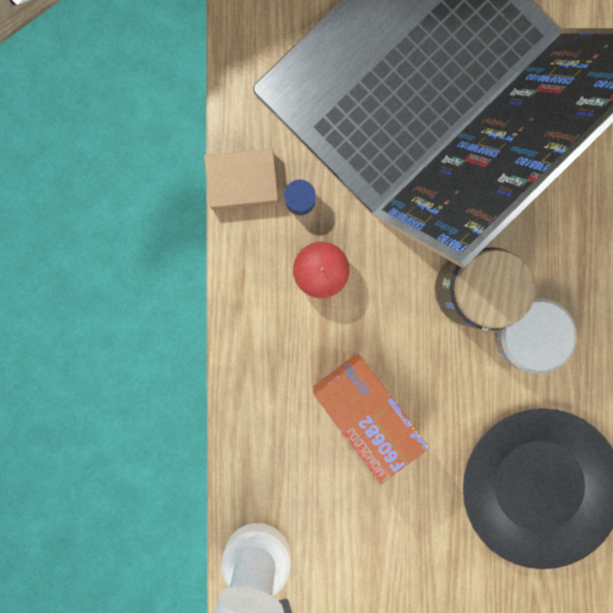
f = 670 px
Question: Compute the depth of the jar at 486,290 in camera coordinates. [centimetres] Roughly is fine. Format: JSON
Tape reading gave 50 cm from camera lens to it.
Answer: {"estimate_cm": 50}

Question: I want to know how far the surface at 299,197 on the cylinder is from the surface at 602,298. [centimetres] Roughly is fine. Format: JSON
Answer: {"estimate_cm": 28}

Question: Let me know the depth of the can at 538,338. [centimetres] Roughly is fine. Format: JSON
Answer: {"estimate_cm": 55}

